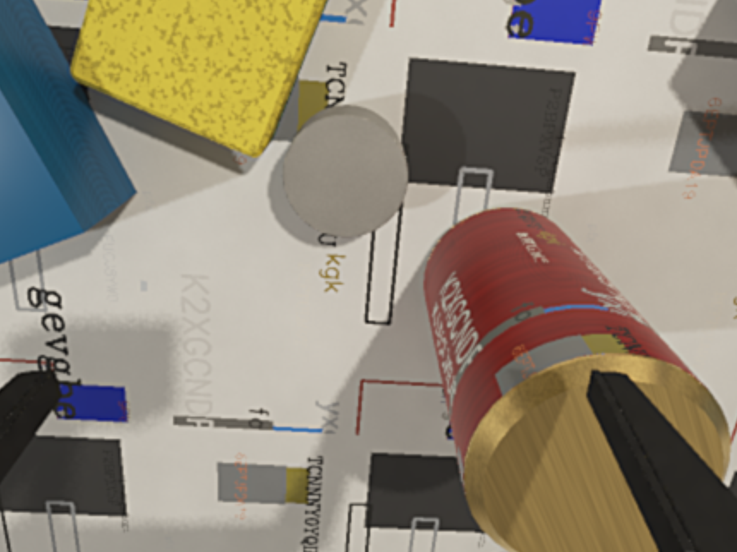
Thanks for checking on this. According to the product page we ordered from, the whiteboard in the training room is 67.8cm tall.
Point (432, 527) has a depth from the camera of 31.3cm.
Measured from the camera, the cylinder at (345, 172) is 21.1cm away.
